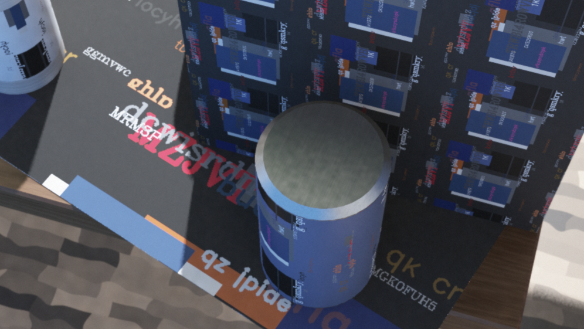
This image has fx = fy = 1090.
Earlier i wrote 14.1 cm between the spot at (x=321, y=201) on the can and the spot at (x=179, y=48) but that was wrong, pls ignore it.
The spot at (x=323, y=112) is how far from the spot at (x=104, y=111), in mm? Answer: about 195 millimeters
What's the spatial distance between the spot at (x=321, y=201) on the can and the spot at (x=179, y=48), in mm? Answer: about 227 millimeters
